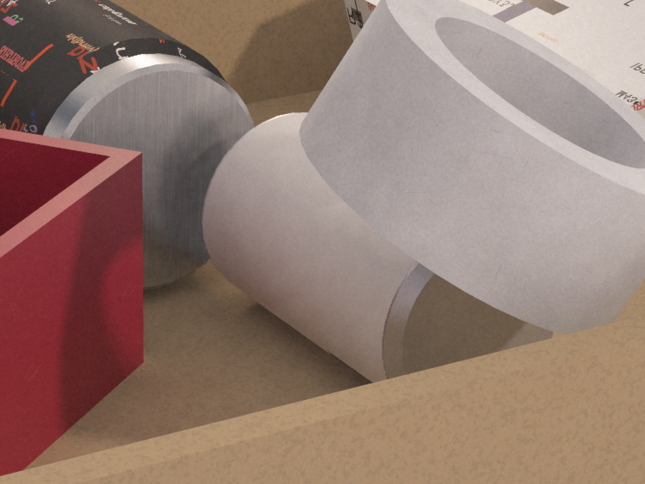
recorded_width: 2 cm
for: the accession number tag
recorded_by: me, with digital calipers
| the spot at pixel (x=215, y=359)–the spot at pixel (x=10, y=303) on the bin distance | 12 cm |
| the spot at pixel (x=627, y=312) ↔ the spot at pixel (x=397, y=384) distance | 24 cm |
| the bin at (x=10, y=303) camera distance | 80 cm |
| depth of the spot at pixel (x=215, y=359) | 90 cm |
